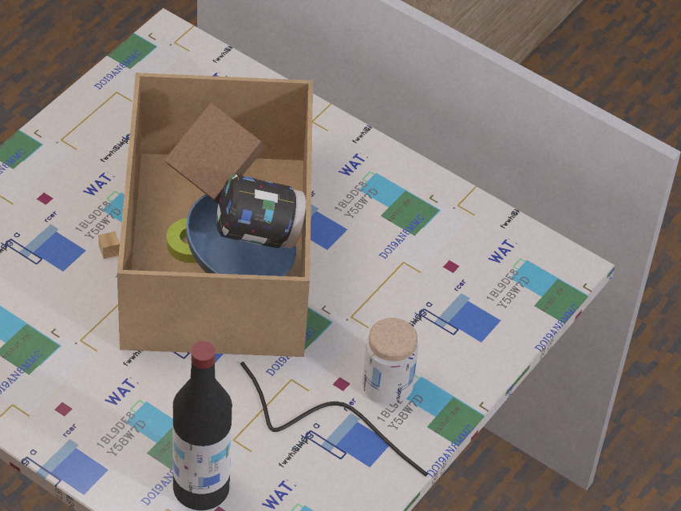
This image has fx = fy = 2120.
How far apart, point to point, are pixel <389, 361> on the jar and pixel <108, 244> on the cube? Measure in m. 0.48 metres.
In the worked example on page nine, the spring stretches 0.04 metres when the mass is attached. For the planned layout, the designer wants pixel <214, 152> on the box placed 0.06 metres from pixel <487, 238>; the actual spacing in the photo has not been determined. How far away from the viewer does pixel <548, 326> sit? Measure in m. 3.06 metres.
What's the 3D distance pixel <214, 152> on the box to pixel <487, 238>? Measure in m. 0.44 metres.
